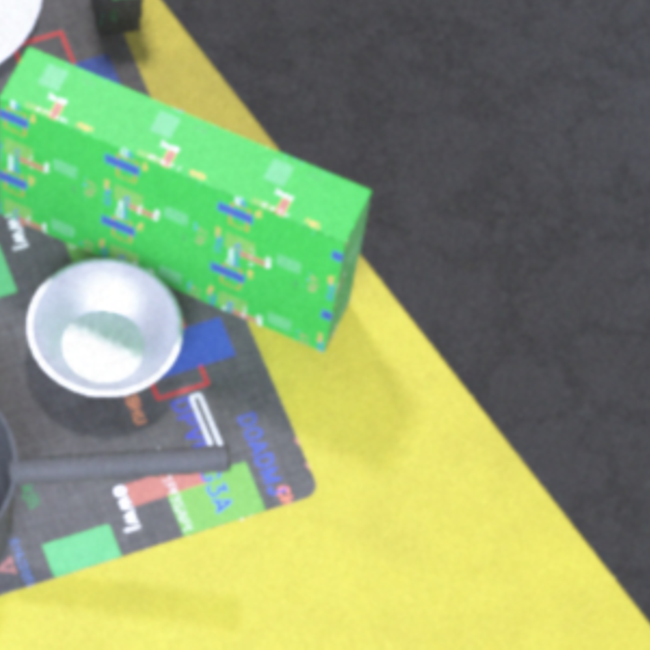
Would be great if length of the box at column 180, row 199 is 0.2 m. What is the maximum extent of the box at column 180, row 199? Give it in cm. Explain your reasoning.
Distance ~ 285.9 cm
Edge pixels: (0, 125), (352, 273)
Span in pixels = sqrt((352 - 0)**2 + (273 - 125)**2) = 382 px
Focal length ~ 3530 px
Physical span = distance * span in pixels / focal length = 285.9 * 382 / 3530 = 30.9 cm
